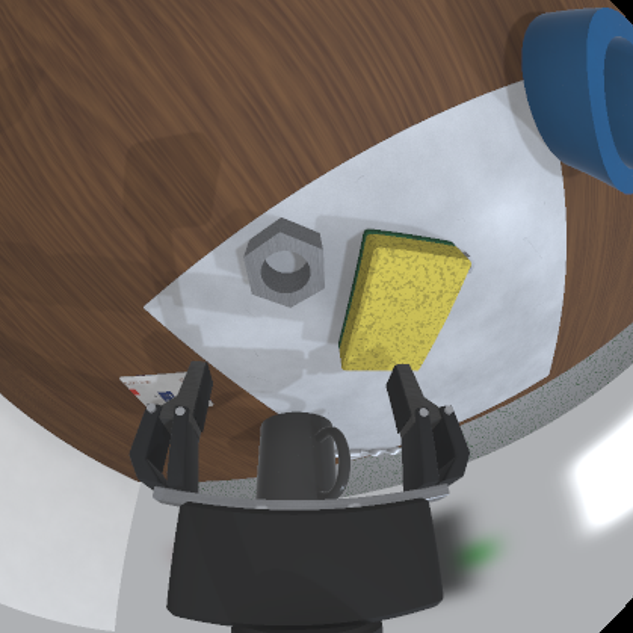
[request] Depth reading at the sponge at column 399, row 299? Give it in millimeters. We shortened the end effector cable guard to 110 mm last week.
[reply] 145 mm.
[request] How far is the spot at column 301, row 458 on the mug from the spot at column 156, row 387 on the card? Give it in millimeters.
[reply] 151 mm.
